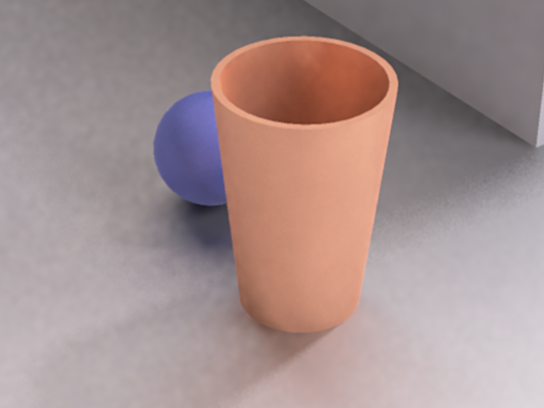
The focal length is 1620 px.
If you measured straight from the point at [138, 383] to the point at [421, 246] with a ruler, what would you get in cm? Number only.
13.8
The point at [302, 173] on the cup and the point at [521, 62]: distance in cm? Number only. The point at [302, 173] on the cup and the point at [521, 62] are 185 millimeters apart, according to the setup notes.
18.5
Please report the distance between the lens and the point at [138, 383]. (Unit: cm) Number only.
58.1
